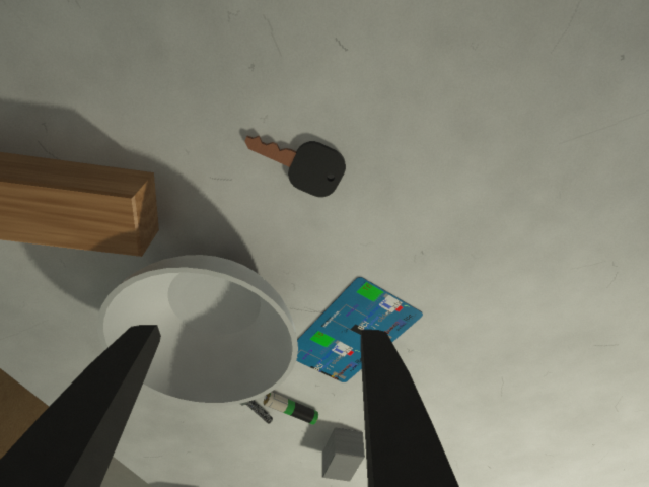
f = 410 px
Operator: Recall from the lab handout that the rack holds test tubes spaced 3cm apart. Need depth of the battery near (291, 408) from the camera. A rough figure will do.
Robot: Maybe 31cm.
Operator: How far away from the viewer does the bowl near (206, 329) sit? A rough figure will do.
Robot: About 27cm.
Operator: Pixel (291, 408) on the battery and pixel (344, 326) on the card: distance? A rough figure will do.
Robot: About 9cm apart.
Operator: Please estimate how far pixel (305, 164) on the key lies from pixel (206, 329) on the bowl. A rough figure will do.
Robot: Around 13cm.
